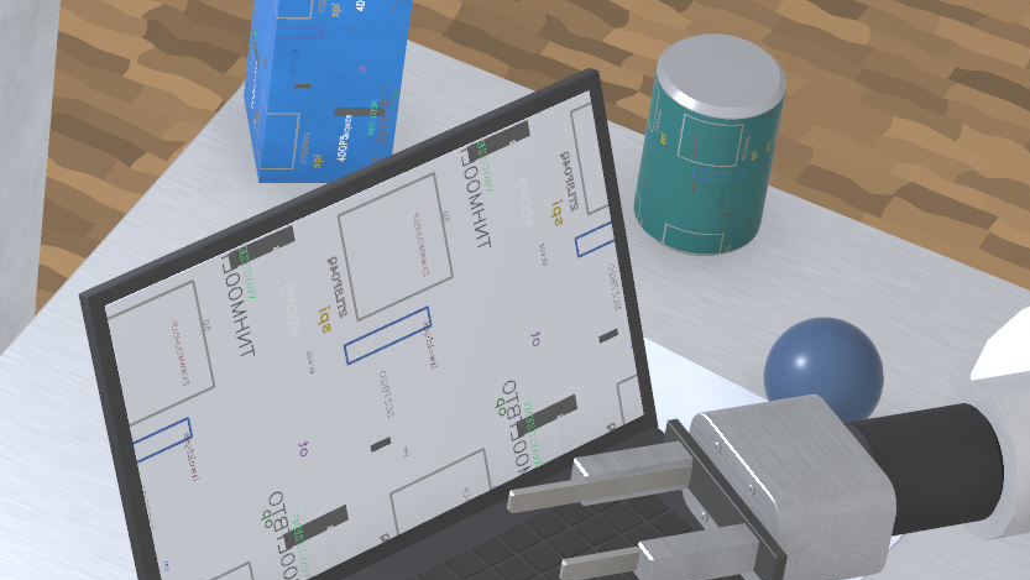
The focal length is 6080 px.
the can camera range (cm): 342
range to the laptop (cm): 324
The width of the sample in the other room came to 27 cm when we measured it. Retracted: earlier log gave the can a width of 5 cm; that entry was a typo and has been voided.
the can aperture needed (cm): 7
